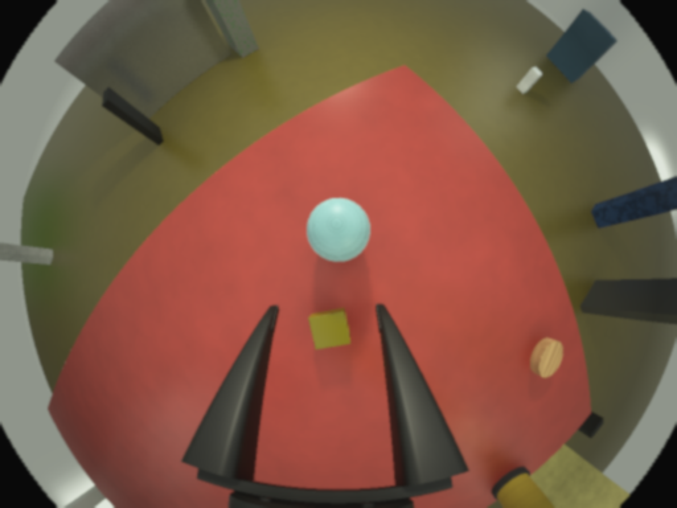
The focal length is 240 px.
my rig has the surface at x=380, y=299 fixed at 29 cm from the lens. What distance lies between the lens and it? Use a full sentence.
The depth of the surface at x=380, y=299 is 29 cm.

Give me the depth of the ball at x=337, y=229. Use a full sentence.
The depth at the ball at x=337, y=229 is 22.8 cm.

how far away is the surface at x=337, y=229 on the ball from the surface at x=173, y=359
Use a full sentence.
The 3D distance between the surface at x=337, y=229 on the ball and the surface at x=173, y=359 comes to 34.5 cm.

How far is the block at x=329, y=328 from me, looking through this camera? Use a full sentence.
The block at x=329, y=328 is at a depth of 26 cm.

